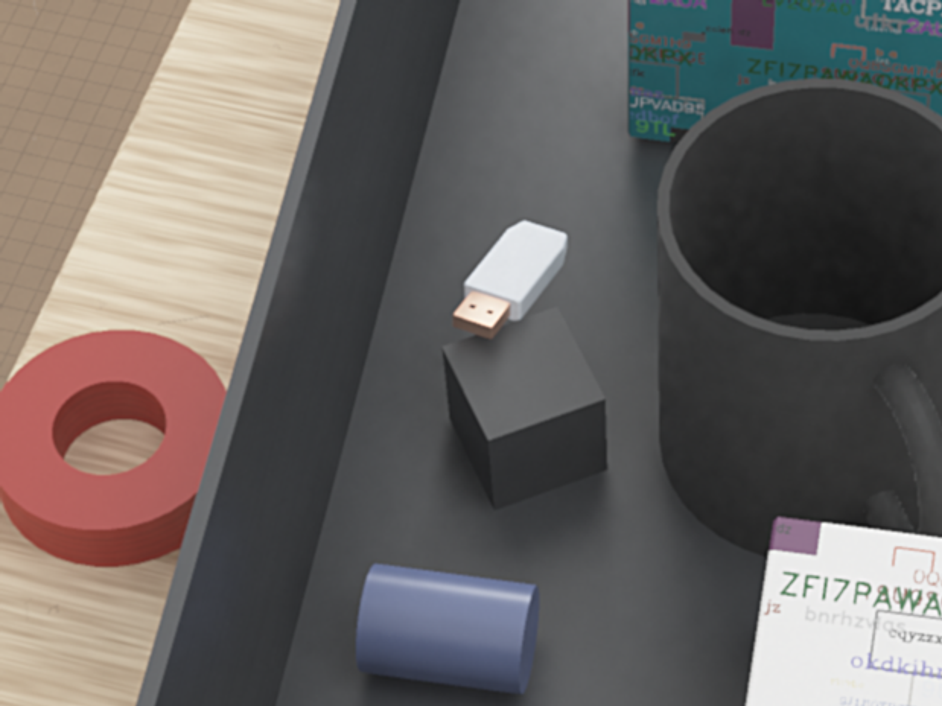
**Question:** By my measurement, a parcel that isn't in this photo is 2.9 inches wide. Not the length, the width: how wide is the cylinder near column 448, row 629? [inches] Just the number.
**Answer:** 1.1

